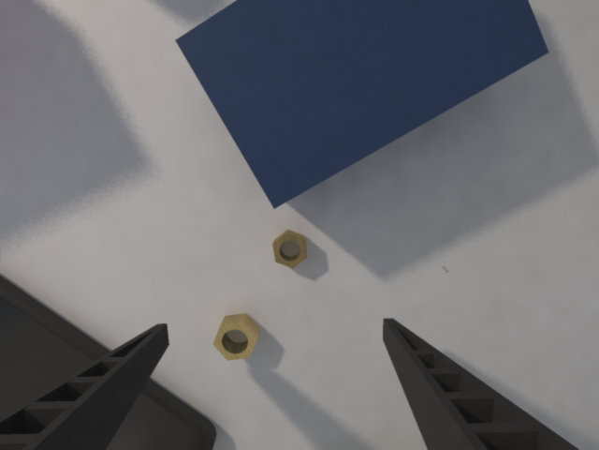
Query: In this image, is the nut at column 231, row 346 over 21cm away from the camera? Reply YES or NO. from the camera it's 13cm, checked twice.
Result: NO.
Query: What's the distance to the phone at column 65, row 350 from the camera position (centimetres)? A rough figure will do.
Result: 13cm.
